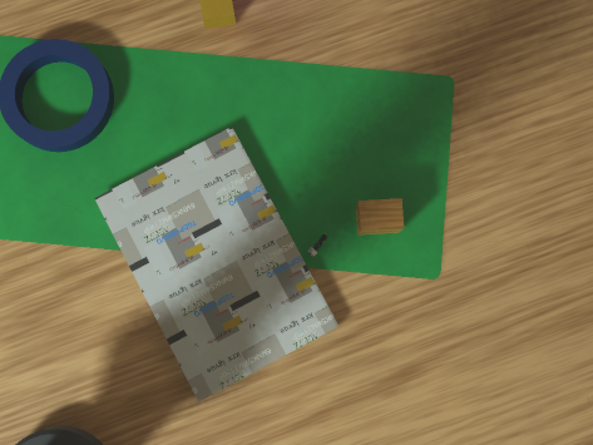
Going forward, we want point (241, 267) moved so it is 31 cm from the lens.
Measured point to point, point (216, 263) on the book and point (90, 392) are 17.3 cm apart.
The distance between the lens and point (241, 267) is 85.6 cm.
